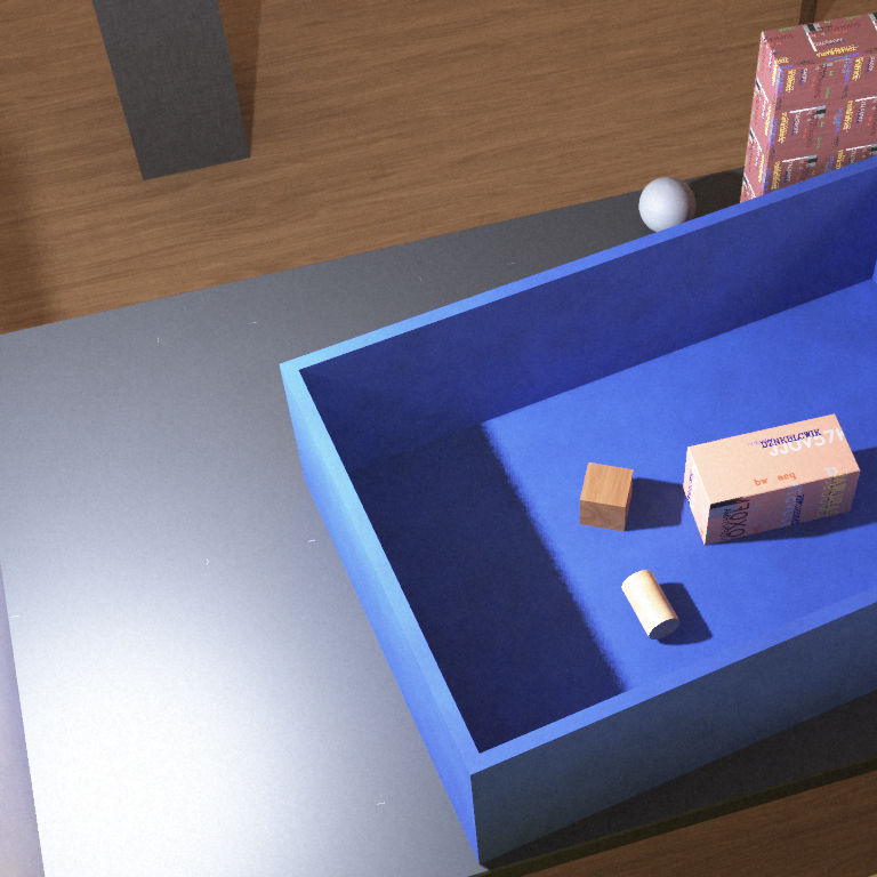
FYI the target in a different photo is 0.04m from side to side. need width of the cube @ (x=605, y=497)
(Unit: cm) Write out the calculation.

Depth ≈ 149.1 cm
Edges: (581, 492), (629, 500)
Apparent span = √((629 − 581)² + (500 − 492)²) = 49 px
Focal length ≈ 1720 px
Physical span = depth × apparent span / focal length = 149.1 × 49 / 1720 = 4.2 cm
